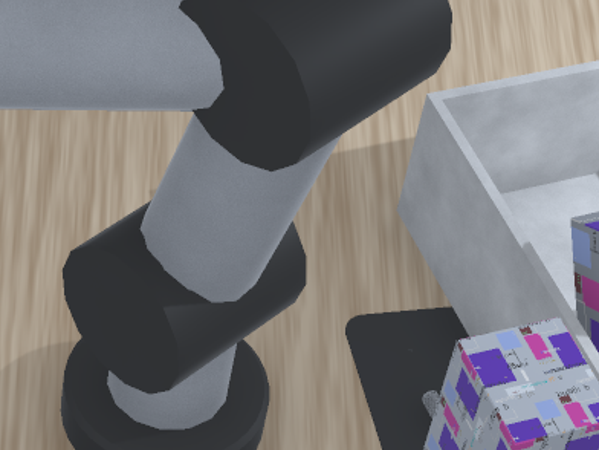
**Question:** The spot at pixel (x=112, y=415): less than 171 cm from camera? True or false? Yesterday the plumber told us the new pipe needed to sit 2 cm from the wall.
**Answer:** True

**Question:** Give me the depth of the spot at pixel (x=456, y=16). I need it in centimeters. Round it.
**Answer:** Approx. 184 cm

